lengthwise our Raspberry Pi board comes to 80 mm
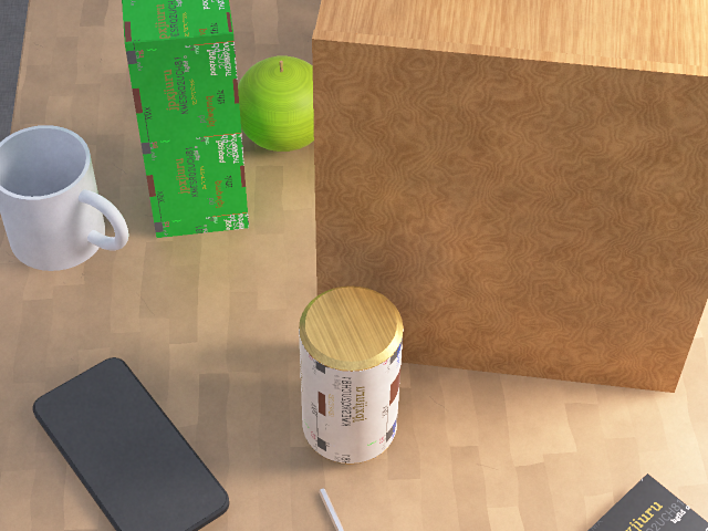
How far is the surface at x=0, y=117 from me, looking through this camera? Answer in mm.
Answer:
2189 mm
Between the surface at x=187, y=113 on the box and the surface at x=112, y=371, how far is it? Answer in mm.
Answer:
191 mm
